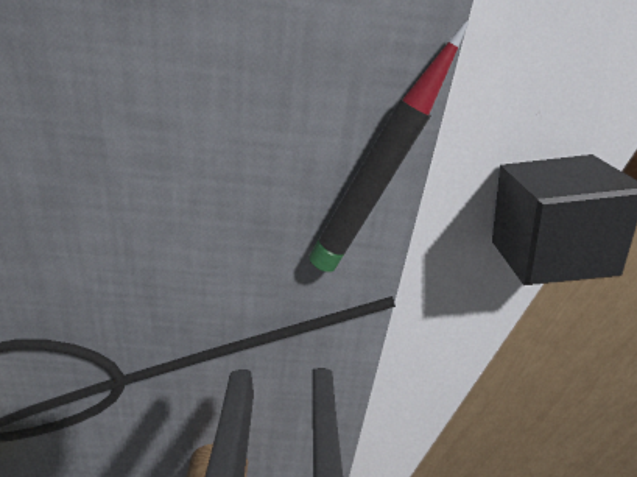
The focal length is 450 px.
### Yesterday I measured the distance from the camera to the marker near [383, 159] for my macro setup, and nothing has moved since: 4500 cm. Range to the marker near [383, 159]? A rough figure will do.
It looks closer to 15 cm, so I'd double-check that 4500 cm.

